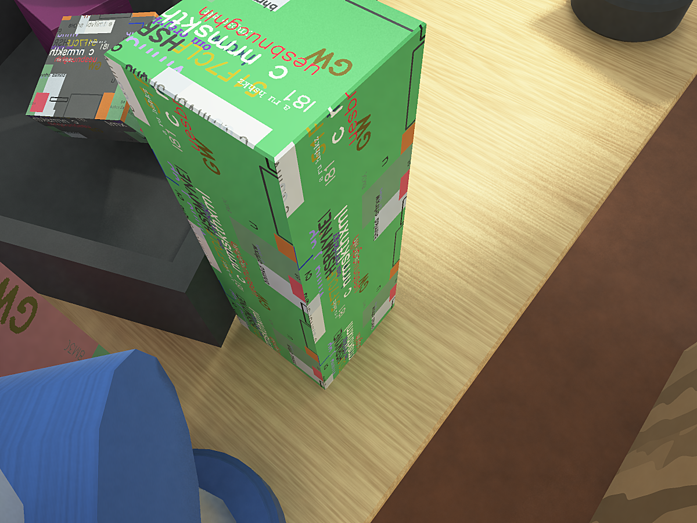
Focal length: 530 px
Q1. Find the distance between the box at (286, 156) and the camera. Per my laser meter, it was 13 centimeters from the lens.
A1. 13 centimeters

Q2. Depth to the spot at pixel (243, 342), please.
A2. 30.8 centimeters

